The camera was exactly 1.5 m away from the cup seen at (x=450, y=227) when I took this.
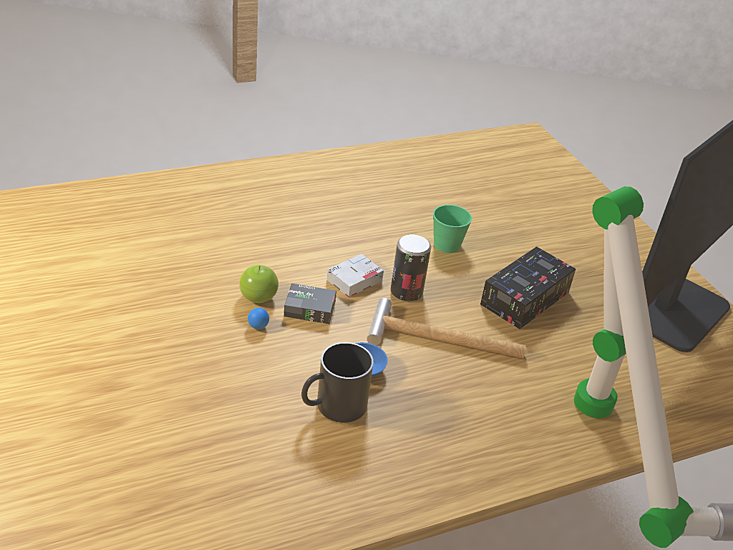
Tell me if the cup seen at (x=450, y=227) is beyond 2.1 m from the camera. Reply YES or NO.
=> NO.
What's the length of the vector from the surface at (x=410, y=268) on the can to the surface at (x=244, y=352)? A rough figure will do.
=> 0.3 m
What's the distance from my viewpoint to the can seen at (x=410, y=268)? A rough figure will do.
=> 1.4 m from the camera.
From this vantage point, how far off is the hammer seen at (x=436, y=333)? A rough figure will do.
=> The camera is 1.4 m from the hammer seen at (x=436, y=333).
